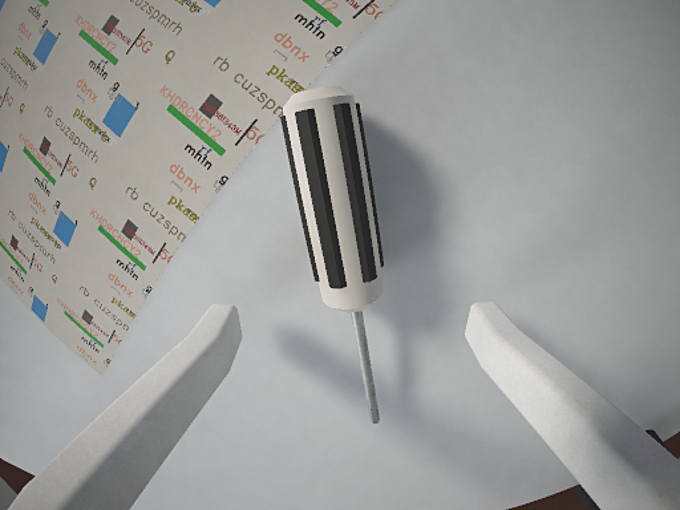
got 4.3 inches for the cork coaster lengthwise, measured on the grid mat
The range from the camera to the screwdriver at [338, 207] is 3.2 inches.
